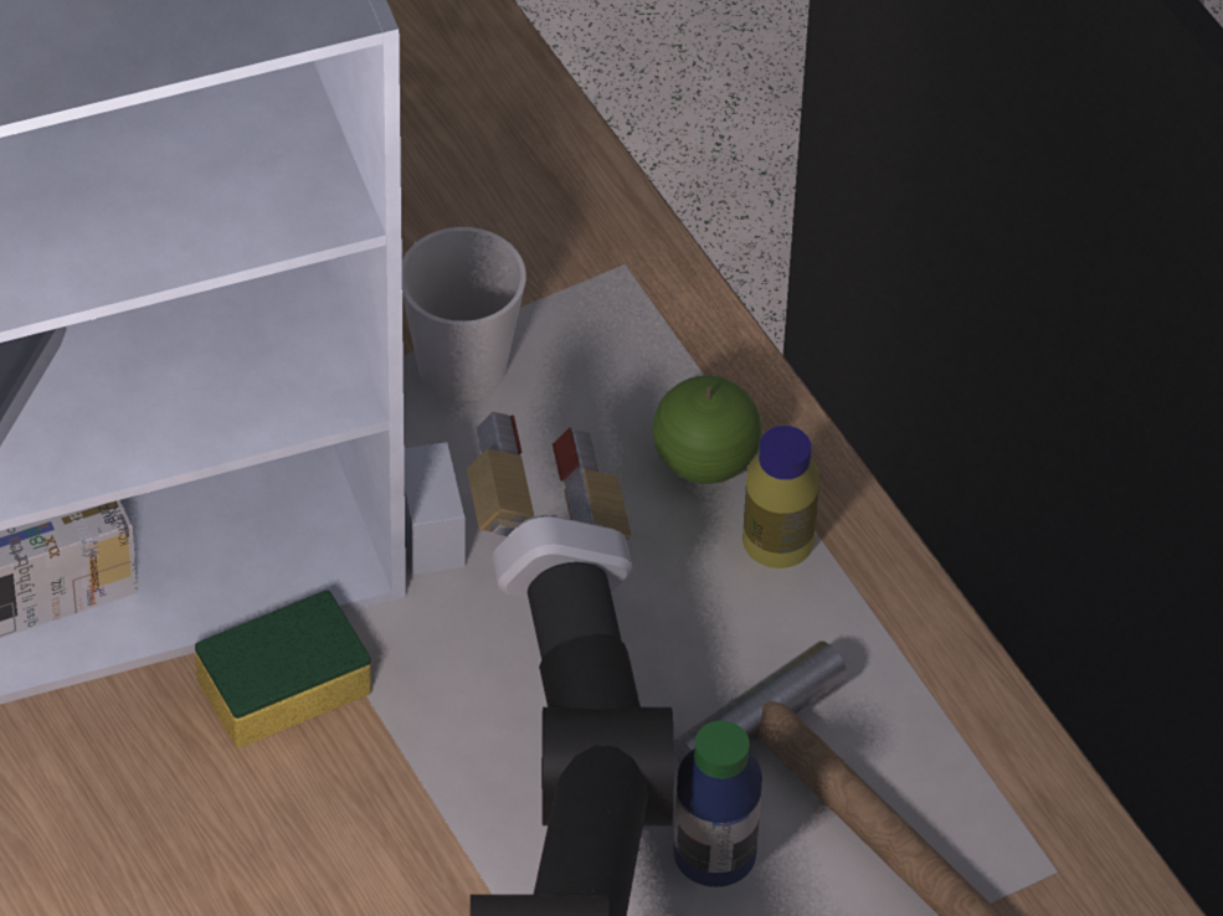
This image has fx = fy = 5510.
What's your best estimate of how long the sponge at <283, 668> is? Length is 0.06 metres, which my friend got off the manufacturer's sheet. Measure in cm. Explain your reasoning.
Physical size: about 6.0 cm, as given
No estimate is needed, so the answer is 6.0 cm.
